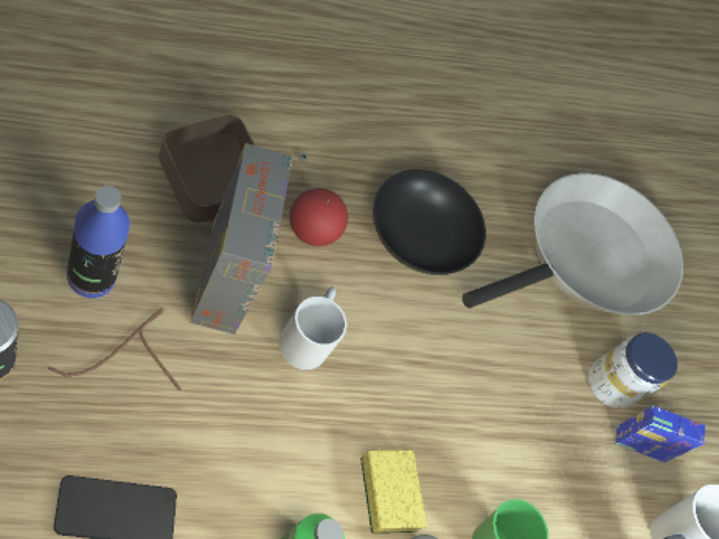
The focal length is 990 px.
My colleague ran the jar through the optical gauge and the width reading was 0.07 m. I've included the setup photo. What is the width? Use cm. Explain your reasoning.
Actual size = 7.0 cm (from the question)
Answer: 7.0 cm
